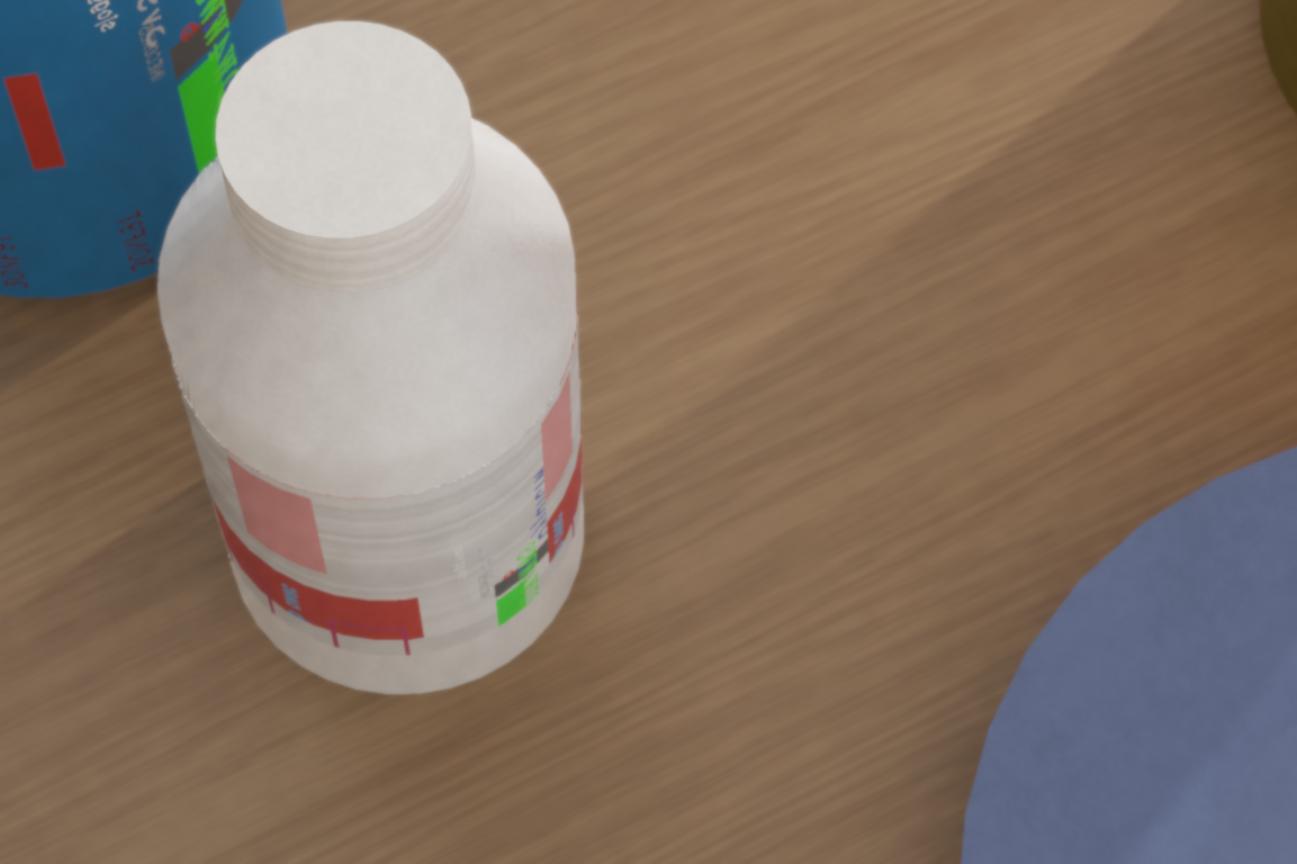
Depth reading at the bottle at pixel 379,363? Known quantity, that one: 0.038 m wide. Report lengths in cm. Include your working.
Real span ~ 3.8 cm (as stated)
Edge pixels: (173, 366), (577, 349)
Span in the image = sqrt((577 - 173)**2 + (366 - 349)**2) = 404 px
Focal length ~ 3090 px
Depth = focal length * real span / span in the image = 3090 * 3.8 / 404 = 29.1 cm
